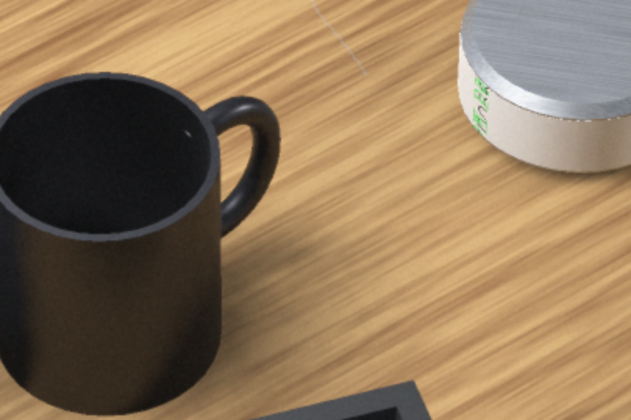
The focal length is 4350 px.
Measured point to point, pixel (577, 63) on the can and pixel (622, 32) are 0.02 meters apart.
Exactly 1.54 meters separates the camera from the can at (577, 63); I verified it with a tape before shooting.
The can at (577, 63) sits 1.54 meters from the camera.
